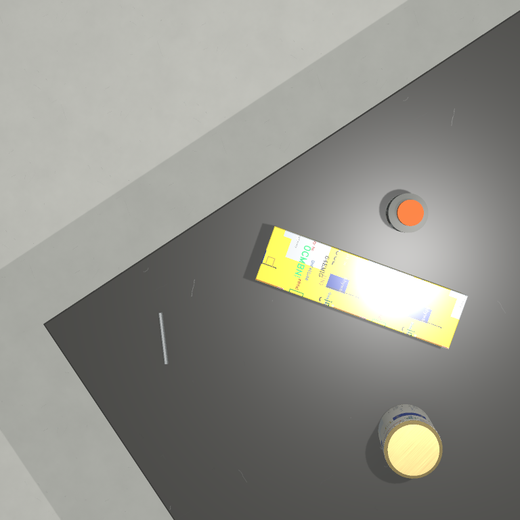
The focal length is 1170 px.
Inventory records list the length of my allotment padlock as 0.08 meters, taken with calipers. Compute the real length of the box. 0.24 meters.
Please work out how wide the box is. That'd be about 0.07 meters.
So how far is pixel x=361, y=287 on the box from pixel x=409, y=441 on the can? ~0.19 meters
